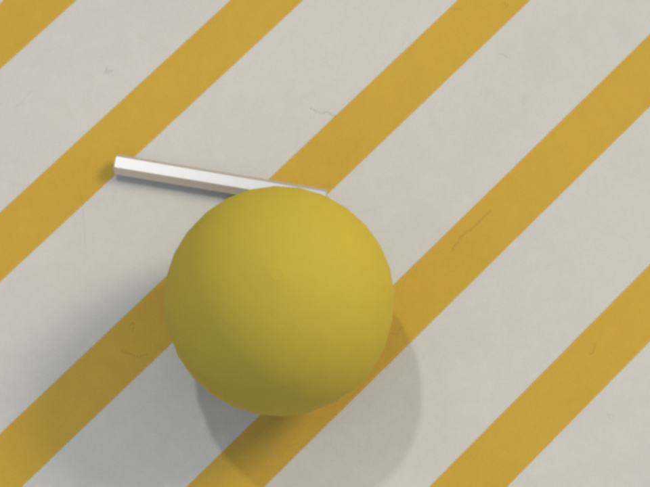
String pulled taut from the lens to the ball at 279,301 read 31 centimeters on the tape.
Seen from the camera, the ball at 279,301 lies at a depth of 31 centimeters.
